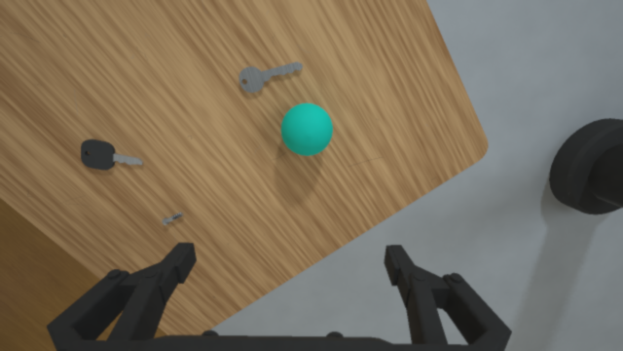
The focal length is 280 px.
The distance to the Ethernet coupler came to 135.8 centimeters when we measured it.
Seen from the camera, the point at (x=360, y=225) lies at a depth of 27.1 centimeters.
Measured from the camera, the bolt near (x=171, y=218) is 24.5 centimeters away.
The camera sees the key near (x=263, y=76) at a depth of 21.6 centimeters.
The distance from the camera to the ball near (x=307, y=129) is 19.6 centimeters.
